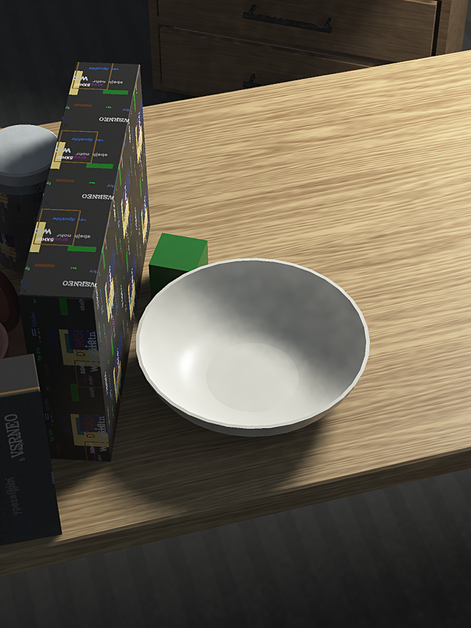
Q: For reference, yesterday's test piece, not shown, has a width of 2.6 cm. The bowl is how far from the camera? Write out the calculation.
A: Real size ≈ 19.4 cm
Opposite edges: (136, 347), (368, 347)
Size in pixels = 368 - 136 = 232 px
Focal length ≈ 1430 px
Distance from the camera = focal length * real size / size in pixels = 1430 * 19.4 / 232 = 119.6 cm
